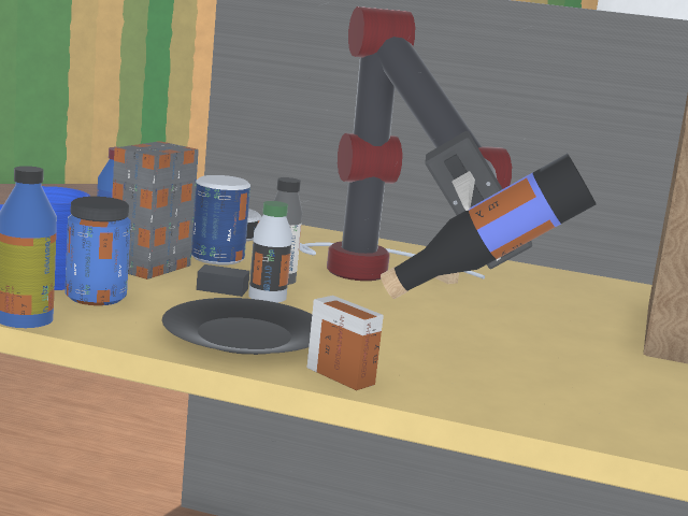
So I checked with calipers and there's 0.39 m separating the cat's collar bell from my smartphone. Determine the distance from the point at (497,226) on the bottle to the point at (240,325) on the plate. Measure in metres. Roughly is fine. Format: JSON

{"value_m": 0.33}

